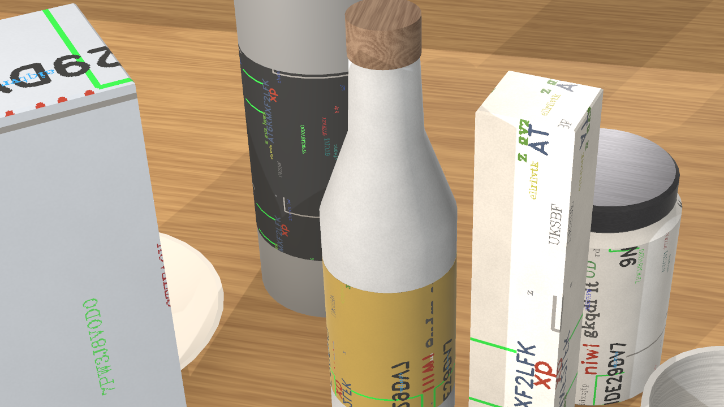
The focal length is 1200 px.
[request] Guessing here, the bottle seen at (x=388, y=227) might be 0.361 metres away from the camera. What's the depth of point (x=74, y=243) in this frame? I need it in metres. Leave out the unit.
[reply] 0.323
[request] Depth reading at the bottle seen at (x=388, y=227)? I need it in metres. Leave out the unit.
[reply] 0.497
